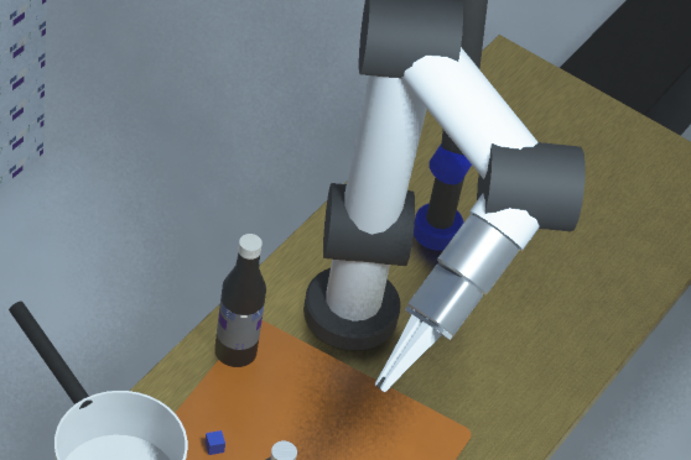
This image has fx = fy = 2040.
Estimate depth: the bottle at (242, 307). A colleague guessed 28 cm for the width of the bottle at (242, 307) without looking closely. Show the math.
Real size ≈ 6.0 cm
Endpoints: (220, 297), (264, 303)
Apparent size = sqrt((264 - 220)^2 + (303 - 297)^2) = 44 px
Distance = focal length * real size / apparent size = 2040 * 6.0 / 44 = 278.2 cm
